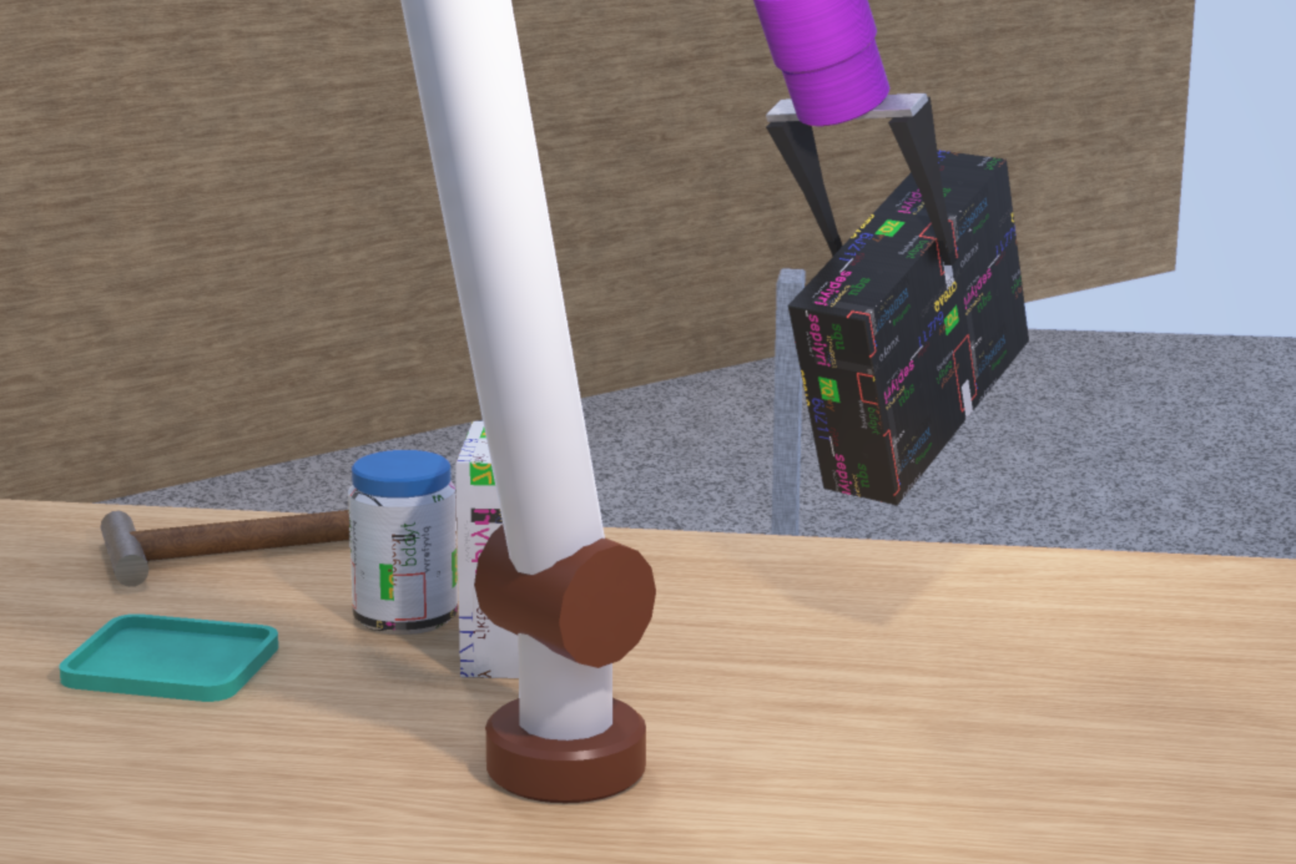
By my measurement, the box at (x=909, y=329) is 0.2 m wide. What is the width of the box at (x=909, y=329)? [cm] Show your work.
Actual size ≈ 20.0 cm (given)
Answer: 20.0 cm
